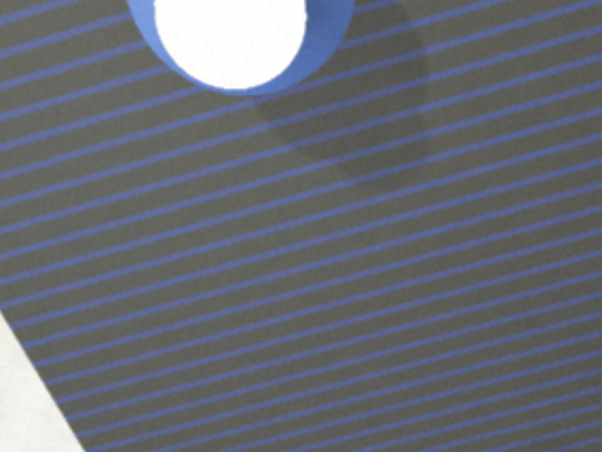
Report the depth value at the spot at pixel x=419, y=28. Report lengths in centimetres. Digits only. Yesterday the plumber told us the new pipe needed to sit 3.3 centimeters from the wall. 28.4
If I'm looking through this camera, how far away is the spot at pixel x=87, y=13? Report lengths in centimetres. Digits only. 28.1
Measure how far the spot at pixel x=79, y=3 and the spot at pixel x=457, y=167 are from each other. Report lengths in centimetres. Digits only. 15.1
